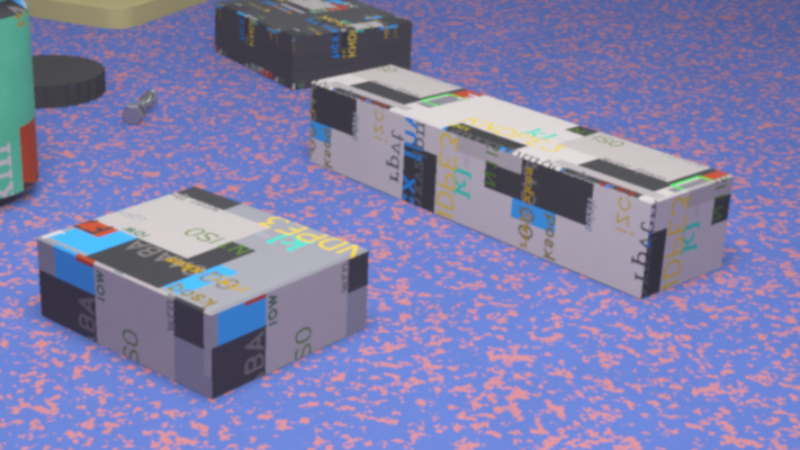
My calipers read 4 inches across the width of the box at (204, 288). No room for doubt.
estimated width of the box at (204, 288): 4 inches
